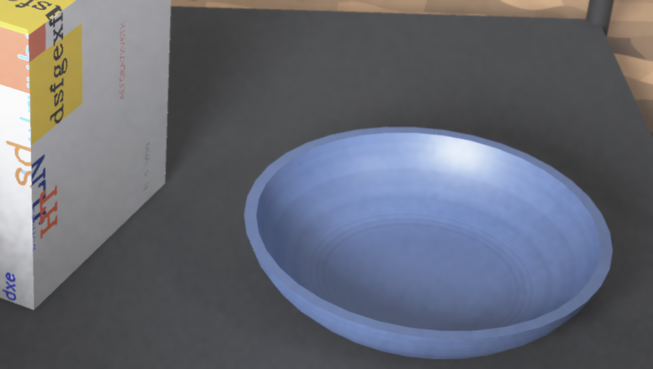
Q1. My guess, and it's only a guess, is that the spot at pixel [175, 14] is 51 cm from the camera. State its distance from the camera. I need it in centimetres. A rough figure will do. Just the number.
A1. 55

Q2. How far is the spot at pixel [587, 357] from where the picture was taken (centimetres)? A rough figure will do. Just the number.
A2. 42

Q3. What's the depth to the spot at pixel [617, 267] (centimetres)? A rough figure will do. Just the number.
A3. 45

